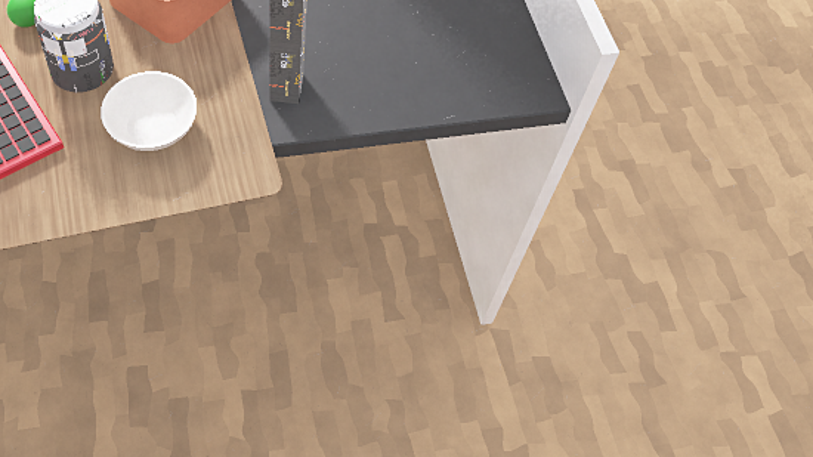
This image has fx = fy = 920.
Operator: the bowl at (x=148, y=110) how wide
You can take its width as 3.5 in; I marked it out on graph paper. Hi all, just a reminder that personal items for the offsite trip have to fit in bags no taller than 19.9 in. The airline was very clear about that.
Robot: 3.5 in, as you mentioned.
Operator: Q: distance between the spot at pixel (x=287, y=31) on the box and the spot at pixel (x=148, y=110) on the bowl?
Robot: Straight line: 6.6 in.
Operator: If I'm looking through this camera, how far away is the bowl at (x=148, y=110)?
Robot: 35 in.
